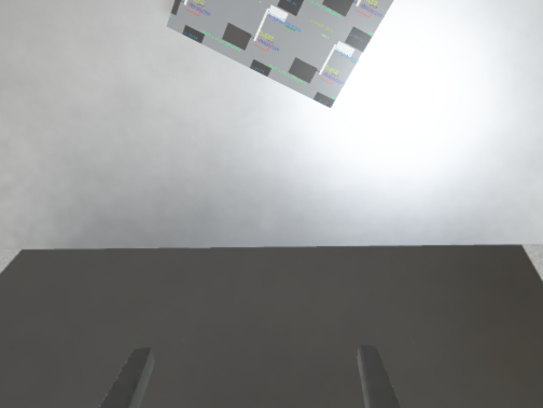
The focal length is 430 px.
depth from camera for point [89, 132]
Maybe 386 millimeters.
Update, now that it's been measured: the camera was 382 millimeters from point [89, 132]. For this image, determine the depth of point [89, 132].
According to the information above, 382 millimeters.
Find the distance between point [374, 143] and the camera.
The depth is 358 millimeters.
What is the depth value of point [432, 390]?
The camera is 544 millimeters from point [432, 390].
